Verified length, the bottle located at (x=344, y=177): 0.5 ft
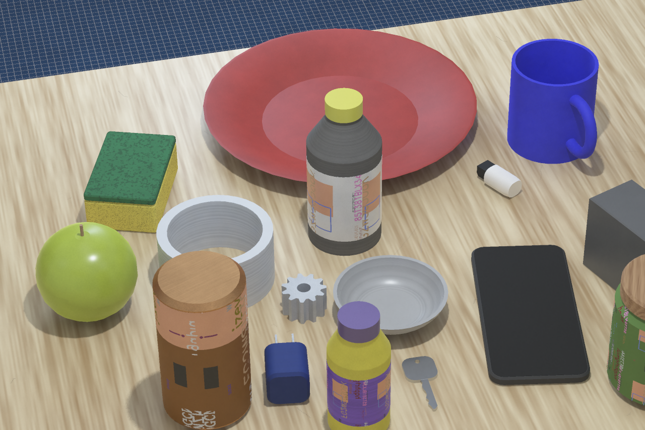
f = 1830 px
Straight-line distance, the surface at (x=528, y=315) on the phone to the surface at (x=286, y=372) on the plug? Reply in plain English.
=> Straight-line distance, the surface at (x=528, y=315) on the phone to the surface at (x=286, y=372) on the plug: 0.7 ft.
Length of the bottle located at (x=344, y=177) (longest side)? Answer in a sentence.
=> Along its longest axis, the bottle located at (x=344, y=177) measures 0.5 ft.
